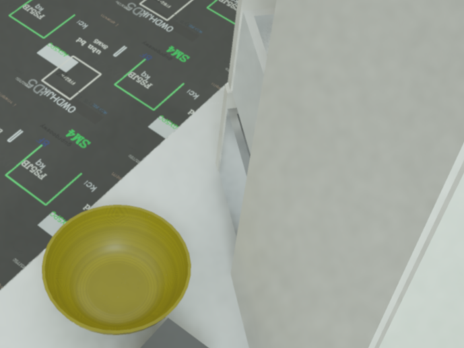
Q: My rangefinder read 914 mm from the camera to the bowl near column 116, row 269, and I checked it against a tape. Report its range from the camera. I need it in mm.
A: 914
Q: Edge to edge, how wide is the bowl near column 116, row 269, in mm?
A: 138
